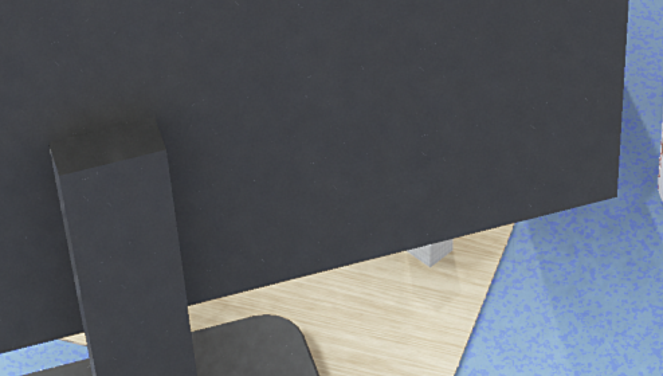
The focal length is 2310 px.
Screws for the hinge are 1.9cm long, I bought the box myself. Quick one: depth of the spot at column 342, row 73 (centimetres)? Around 118.7cm
